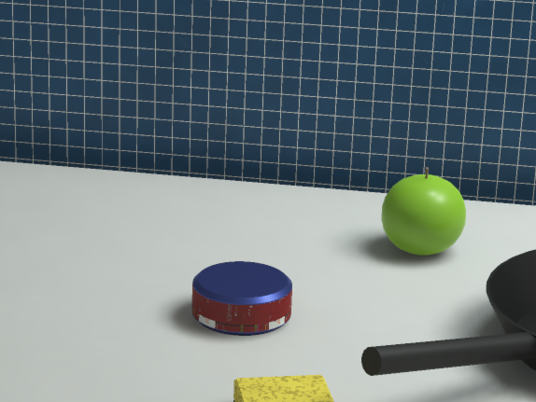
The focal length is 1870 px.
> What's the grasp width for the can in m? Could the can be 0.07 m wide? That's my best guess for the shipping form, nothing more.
0.08
